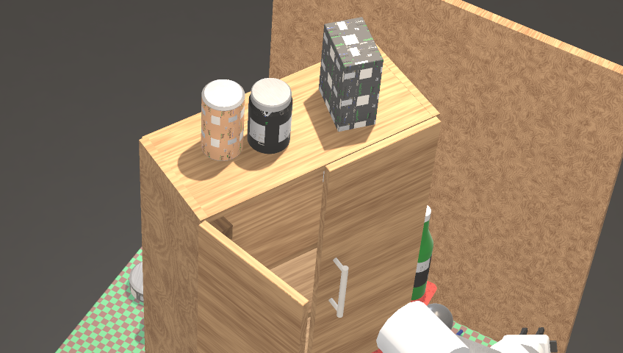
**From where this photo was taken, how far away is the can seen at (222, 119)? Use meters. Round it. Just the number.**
2.6

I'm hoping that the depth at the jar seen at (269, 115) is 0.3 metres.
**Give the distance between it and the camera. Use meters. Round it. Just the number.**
2.6

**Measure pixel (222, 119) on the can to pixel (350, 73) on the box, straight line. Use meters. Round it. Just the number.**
0.2

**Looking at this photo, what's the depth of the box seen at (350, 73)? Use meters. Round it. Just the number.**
2.6

